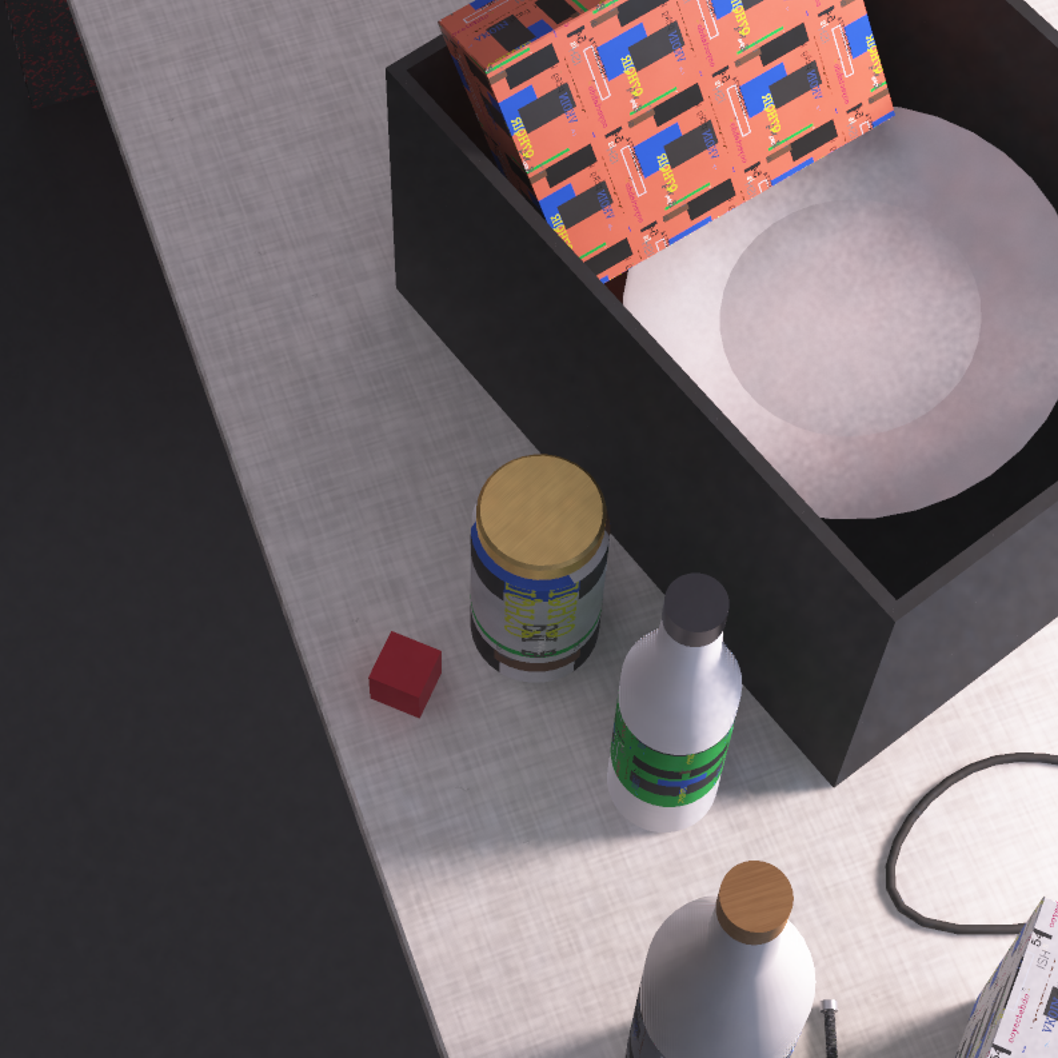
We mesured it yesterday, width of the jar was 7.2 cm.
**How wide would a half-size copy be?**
3.6 cm

